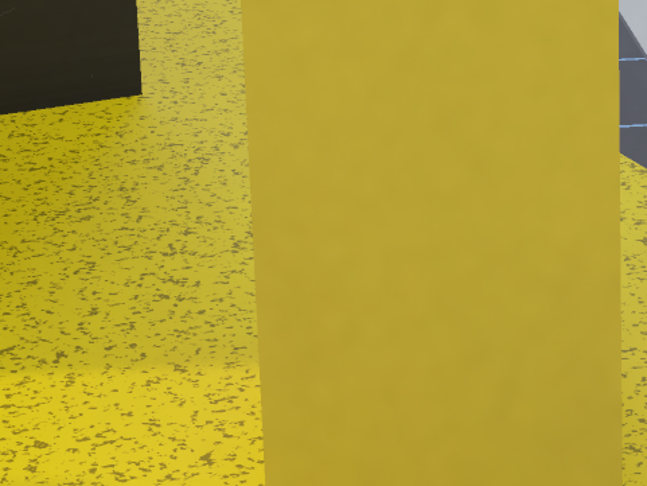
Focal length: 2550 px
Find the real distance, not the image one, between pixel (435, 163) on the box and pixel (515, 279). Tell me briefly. Roughly 0.017 m in a straight line.
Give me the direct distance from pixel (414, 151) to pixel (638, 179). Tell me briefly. approx 0.161 m
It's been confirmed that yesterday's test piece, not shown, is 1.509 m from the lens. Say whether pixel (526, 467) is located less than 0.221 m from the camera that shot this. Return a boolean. False
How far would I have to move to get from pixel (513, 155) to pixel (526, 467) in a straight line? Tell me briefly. approx 0.04 m
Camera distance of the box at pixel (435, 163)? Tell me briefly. I'd estimate 0.303 m.
